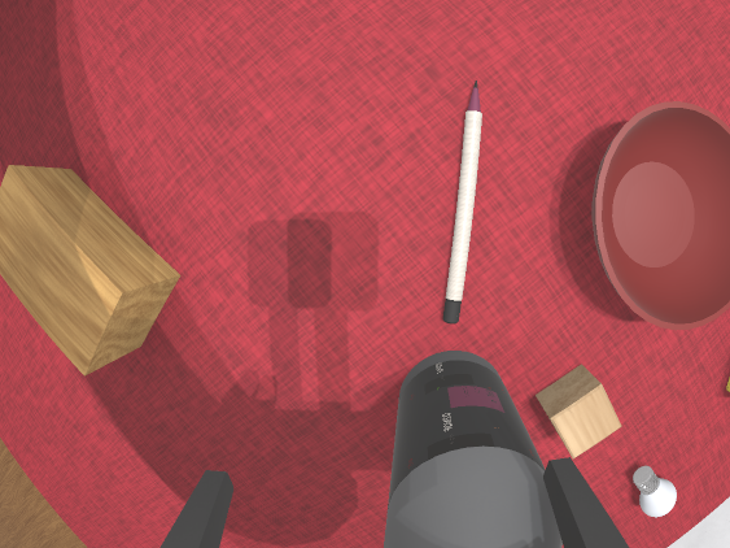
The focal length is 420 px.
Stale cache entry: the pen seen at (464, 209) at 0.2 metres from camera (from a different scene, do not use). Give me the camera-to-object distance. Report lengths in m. The pen seen at (464, 209) sits about 0.191 metres away.
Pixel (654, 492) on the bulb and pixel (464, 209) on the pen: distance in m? Somewhere around 0.208 metres.
